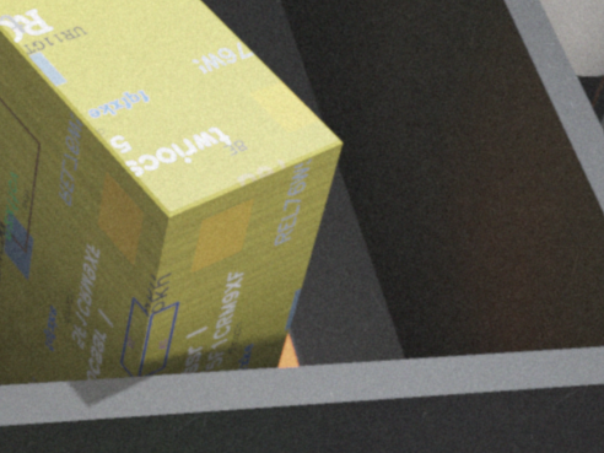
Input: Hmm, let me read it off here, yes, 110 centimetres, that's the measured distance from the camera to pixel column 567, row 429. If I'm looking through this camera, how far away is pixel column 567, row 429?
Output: 110 centimetres.
